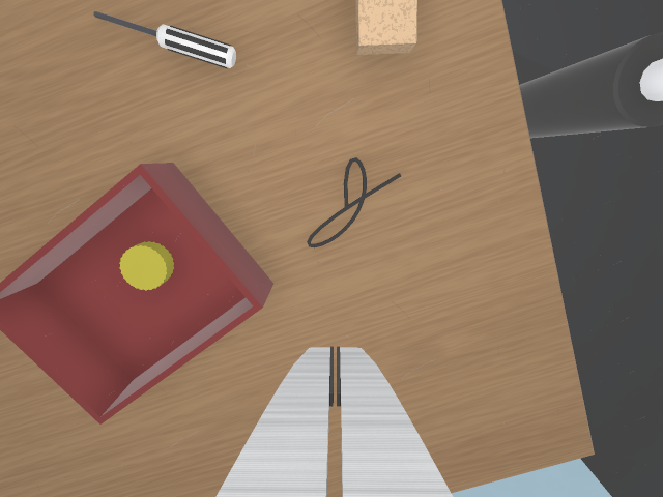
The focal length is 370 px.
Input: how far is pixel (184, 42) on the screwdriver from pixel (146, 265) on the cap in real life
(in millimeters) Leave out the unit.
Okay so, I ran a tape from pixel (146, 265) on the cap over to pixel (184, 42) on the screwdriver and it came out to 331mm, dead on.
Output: 331
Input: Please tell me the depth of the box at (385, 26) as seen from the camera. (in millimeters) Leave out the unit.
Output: 482
